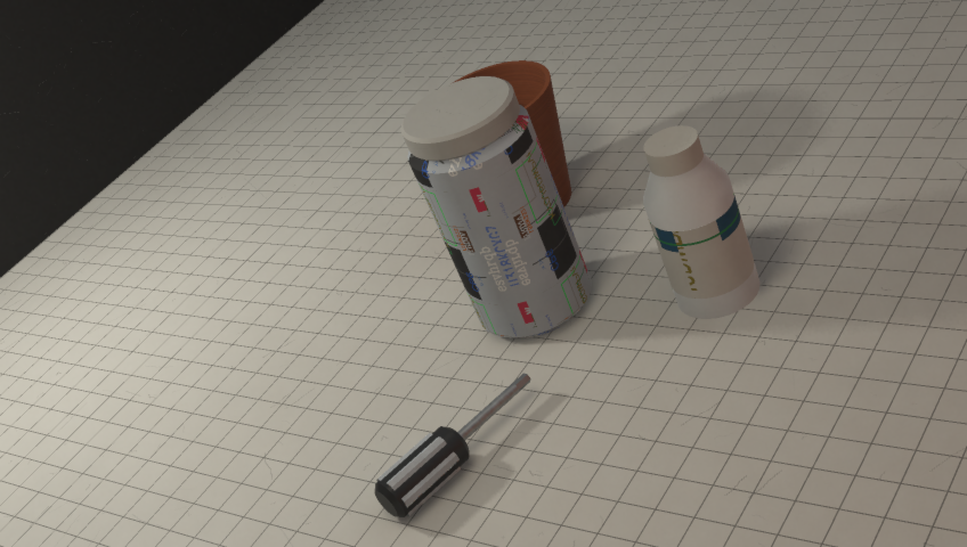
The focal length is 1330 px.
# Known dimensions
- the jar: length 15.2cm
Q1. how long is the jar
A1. 15.2cm.

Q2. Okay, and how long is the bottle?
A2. 11cm.

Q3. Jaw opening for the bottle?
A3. 4.7cm.

